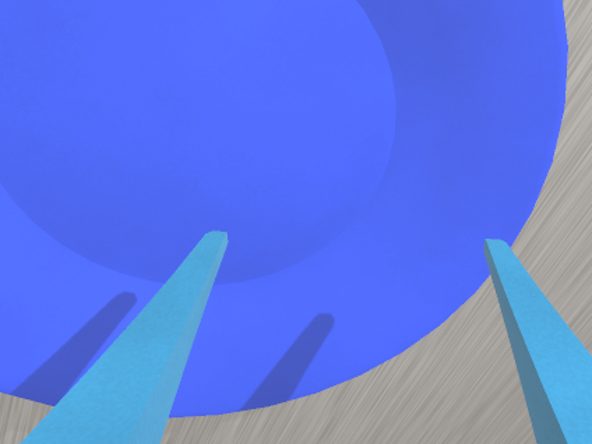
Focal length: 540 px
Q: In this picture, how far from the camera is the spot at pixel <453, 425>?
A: Depth: 27.4 cm.
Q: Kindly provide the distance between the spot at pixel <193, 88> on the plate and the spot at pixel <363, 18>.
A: They're about 5.2 cm apart.
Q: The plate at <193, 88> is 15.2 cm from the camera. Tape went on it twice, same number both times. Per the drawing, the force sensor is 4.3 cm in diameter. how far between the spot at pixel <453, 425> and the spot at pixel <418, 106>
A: It comes to 18.3 cm.
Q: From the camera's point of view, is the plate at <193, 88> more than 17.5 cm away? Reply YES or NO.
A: NO
